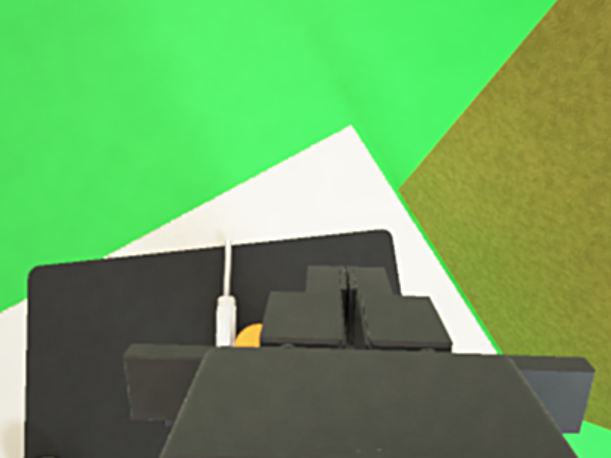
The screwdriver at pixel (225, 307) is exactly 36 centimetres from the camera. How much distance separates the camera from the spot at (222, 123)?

About 111.3 centimetres.

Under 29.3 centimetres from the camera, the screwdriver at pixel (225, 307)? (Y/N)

N.

